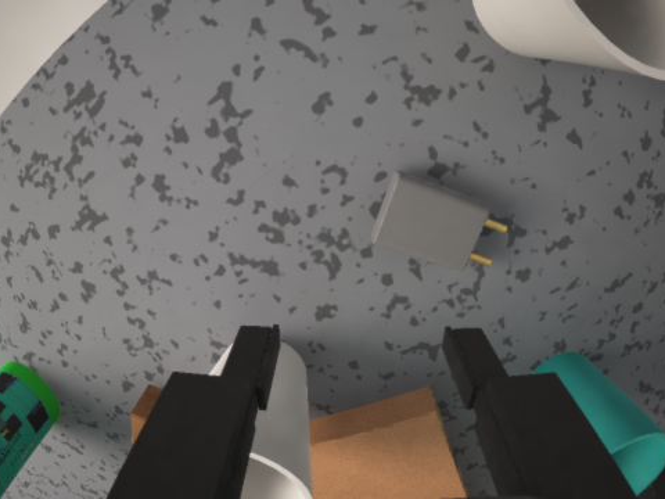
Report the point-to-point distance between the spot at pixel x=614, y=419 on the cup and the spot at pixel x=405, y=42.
approximately 21 centimeters
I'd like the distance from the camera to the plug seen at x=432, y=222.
approximately 18 centimeters
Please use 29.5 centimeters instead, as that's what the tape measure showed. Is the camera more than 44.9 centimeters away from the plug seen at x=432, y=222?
no
